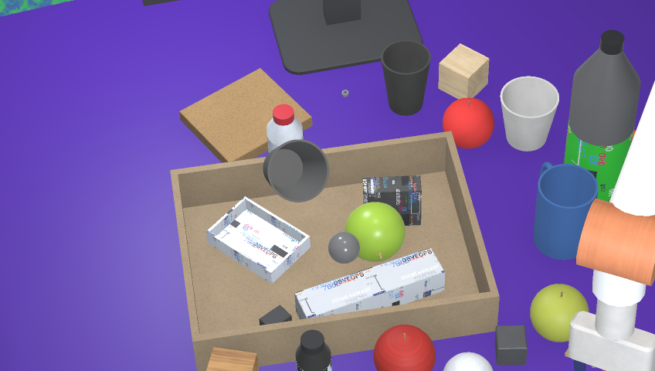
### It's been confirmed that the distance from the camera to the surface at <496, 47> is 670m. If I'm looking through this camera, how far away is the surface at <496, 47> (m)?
It looks closer to 2.56m, so I'd double-check that 670m.

